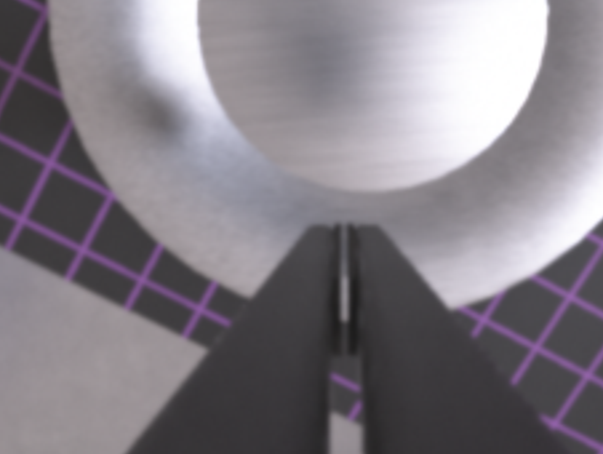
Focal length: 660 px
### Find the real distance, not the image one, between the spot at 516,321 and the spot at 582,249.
1.9 inches.

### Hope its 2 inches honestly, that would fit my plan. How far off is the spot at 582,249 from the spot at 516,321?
1.9 inches.

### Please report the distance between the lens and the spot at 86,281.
12.9 inches.

